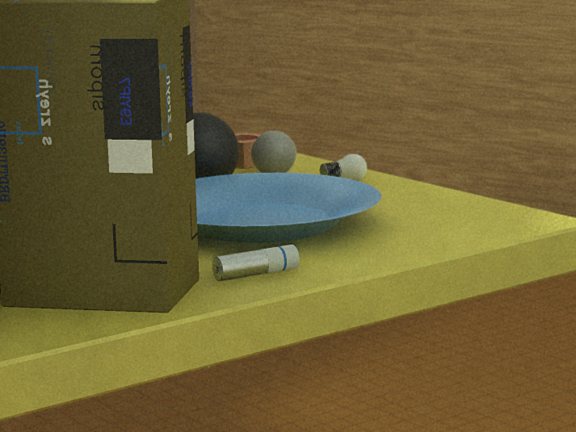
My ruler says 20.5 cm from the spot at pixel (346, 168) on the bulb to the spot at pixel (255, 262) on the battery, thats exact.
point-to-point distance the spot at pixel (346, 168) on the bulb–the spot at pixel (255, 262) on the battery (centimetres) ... 20.5
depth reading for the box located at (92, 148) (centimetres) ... 65.1
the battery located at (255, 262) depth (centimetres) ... 71.1
